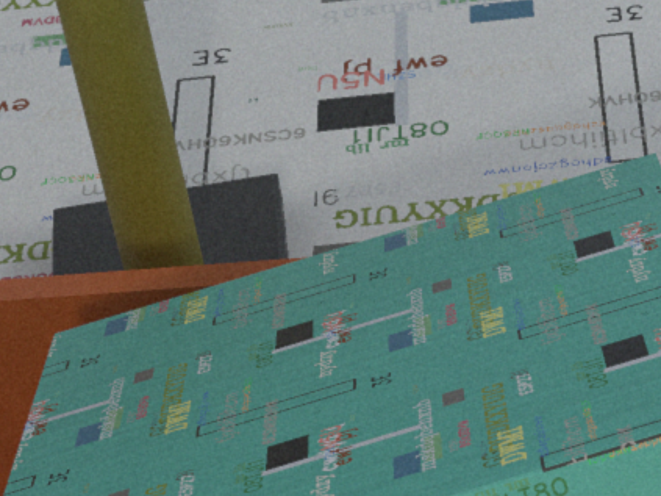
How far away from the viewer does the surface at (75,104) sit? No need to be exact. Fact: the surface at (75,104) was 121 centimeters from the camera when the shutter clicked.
121 centimeters
